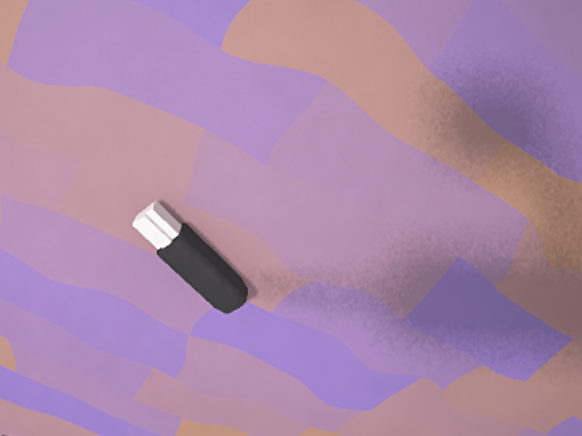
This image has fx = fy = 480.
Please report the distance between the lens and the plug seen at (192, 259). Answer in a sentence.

The depth of the plug seen at (192, 259) is 18.4 centimetres.

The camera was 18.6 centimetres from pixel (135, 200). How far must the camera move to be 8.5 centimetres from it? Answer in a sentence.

That would be 10.1 centimetres.

